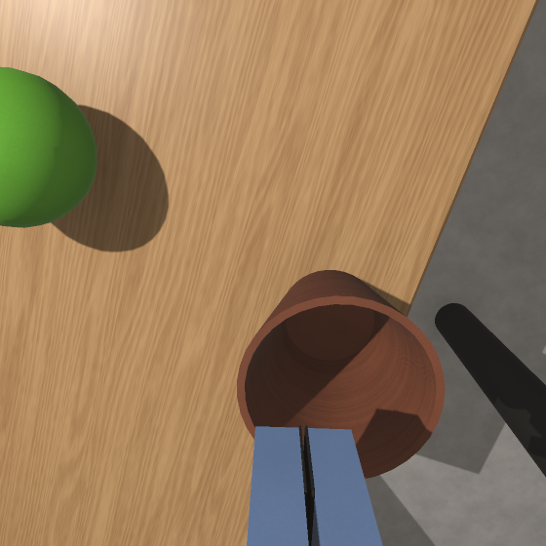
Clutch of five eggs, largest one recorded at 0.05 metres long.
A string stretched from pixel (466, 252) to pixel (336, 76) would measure 0.99 metres.
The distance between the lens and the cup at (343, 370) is 0.23 metres.
